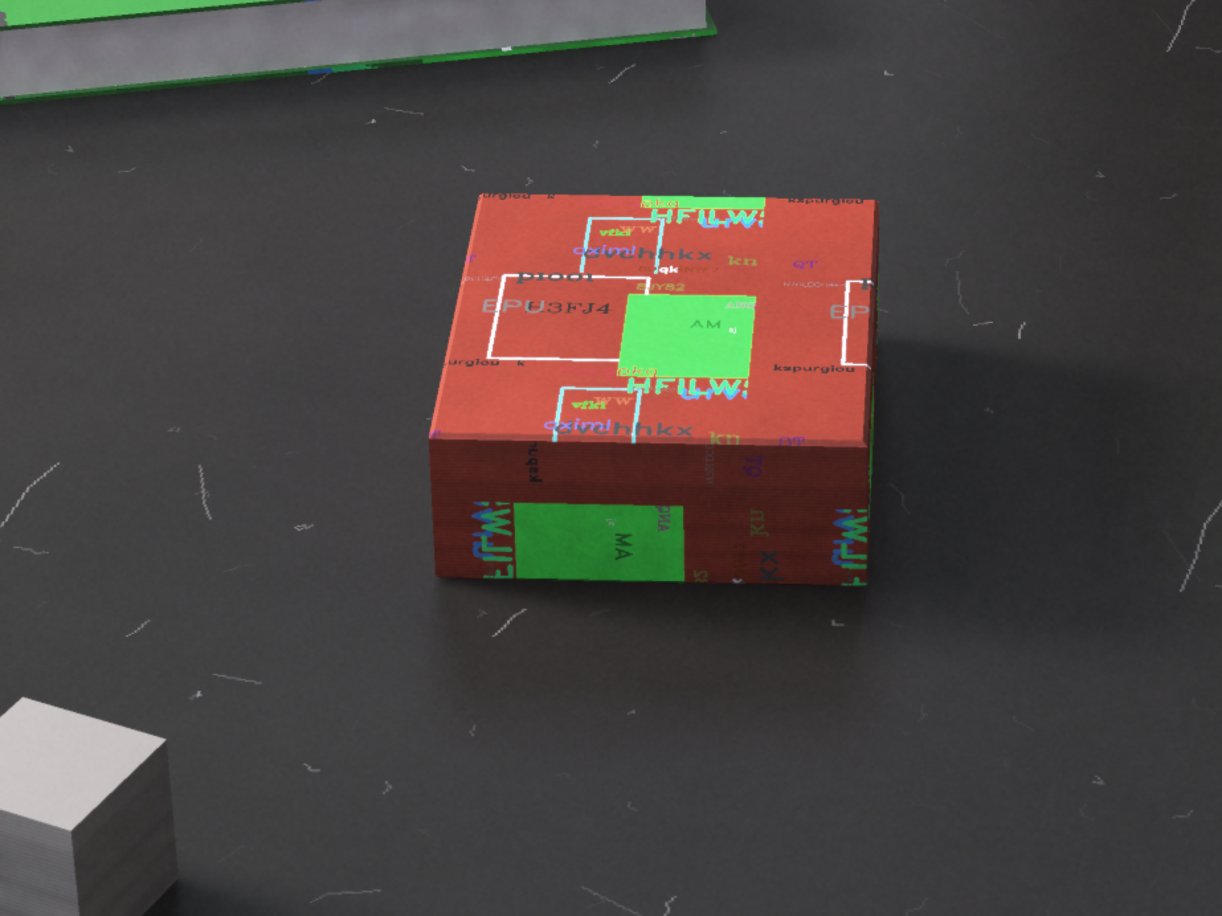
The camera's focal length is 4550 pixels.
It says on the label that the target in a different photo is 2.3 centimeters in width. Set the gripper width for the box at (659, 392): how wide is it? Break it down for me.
Distance from the camera: about 74.8 cm
Endpoints: (439, 384), (874, 393)
Size in the image = sqrt((874 - 439)^2 + (393 - 384)^2) = 435 px
Physical size = distance from the camera * size in the image / focal length = 74.8 * 435 / 4550 = 7.2 cm
